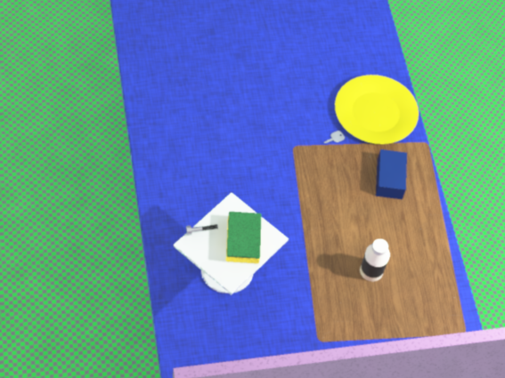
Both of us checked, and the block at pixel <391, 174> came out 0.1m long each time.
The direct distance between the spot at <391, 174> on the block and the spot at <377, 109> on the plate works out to 0.19m.
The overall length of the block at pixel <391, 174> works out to 0.1m.
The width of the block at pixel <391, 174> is 0.06m.
